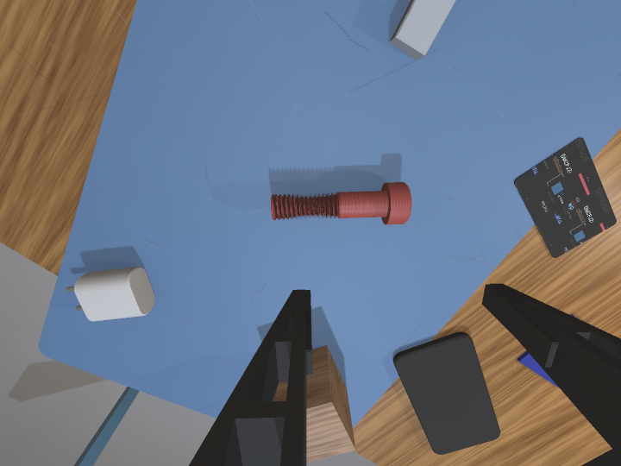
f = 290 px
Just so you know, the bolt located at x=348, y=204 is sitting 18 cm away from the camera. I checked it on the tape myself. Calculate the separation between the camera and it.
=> 18 cm
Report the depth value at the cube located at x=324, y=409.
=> 20 cm
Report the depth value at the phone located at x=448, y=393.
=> 26 cm
